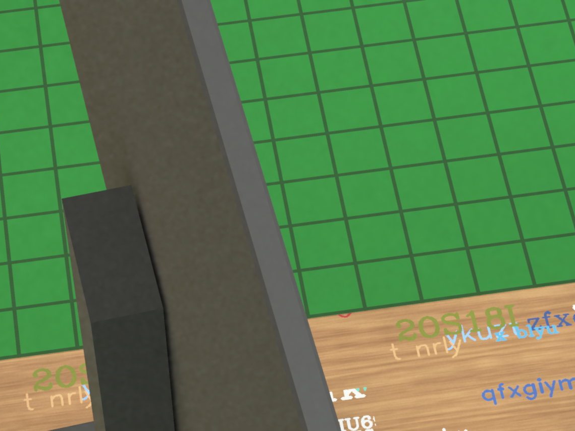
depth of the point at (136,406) 831 millimetres
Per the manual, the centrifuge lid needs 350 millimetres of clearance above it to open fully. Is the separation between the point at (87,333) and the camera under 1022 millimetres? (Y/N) Y
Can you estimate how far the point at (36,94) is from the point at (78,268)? 1562 millimetres
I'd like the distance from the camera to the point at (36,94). 2344 millimetres
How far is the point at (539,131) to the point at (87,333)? 1519 millimetres
